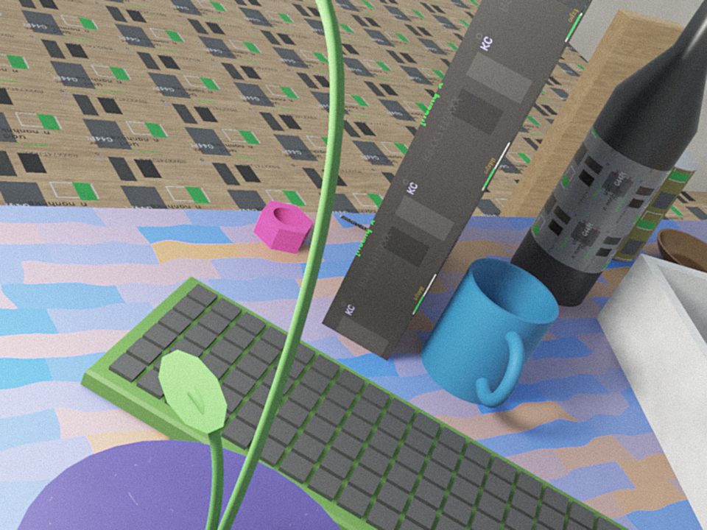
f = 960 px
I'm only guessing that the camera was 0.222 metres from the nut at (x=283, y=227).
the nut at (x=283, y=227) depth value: 0.741 metres.
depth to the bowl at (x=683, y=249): 1.059 metres.
